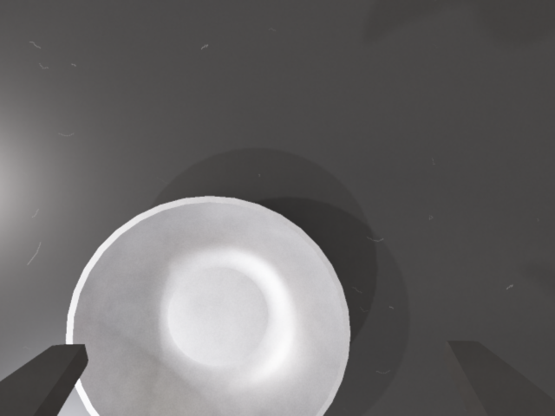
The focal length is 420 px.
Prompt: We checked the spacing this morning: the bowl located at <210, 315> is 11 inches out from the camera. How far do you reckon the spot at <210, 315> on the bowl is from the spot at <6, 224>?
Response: roughly 5.7 inches

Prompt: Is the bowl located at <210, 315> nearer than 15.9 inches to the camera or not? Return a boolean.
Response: true

